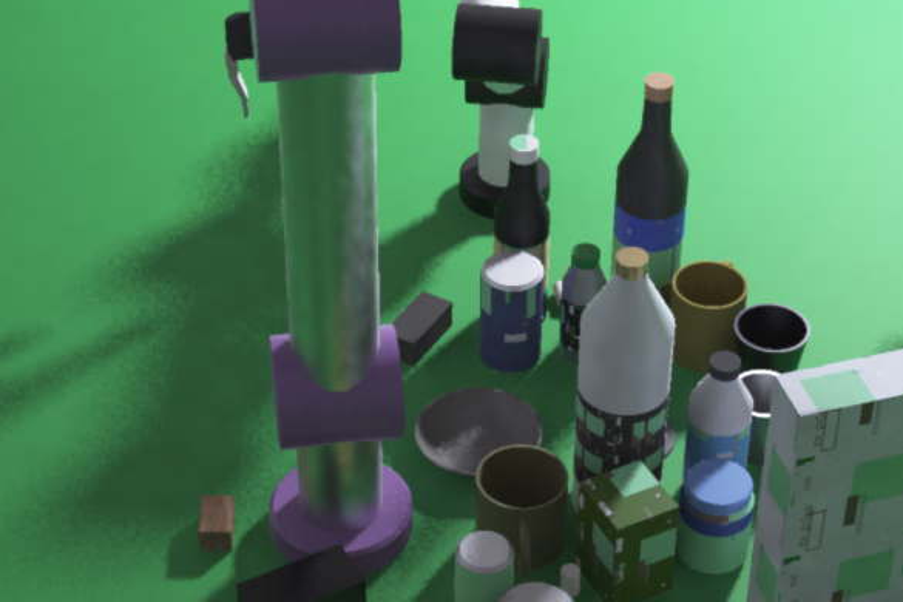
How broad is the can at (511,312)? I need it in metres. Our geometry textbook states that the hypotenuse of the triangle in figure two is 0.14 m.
0.06 m.
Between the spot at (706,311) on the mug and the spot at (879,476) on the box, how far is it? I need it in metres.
0.39 m.
